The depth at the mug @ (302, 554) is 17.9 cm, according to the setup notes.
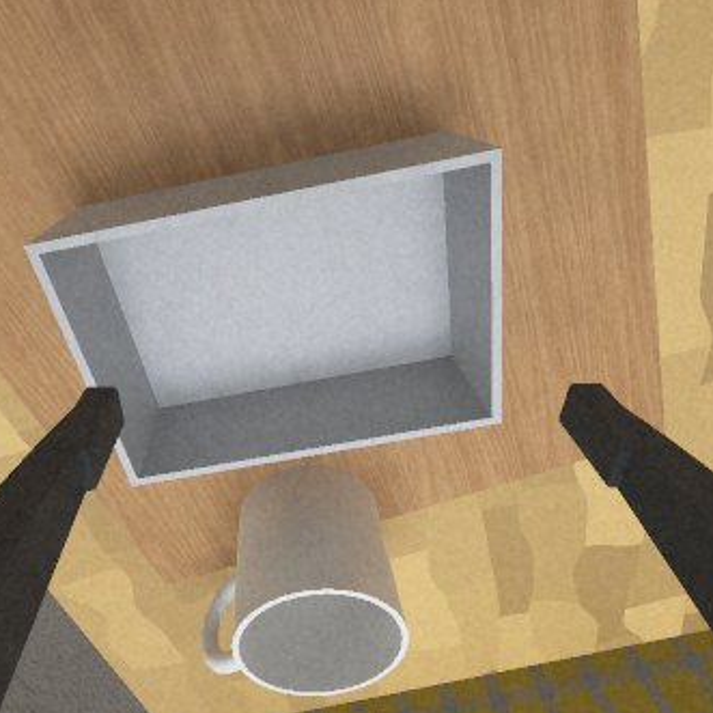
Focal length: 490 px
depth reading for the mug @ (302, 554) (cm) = 17.9
